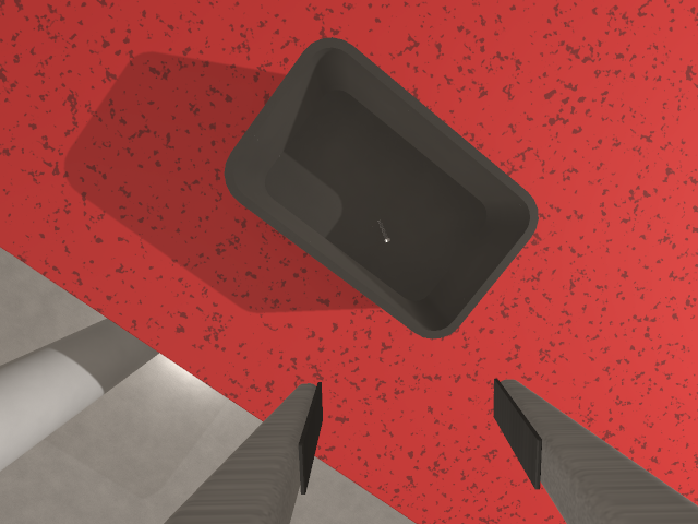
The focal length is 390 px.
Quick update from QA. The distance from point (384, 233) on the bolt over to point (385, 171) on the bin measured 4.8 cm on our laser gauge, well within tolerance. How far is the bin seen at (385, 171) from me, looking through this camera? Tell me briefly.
The distance between the lens and the bin seen at (385, 171) is 30.6 cm.
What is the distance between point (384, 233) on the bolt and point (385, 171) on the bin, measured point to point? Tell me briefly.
From point (384, 233) on the bolt to point (385, 171) on the bin it is 4.8 cm.
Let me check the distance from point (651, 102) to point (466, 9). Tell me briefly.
Between point (651, 102) and point (466, 9), the distance is 16.6 cm.
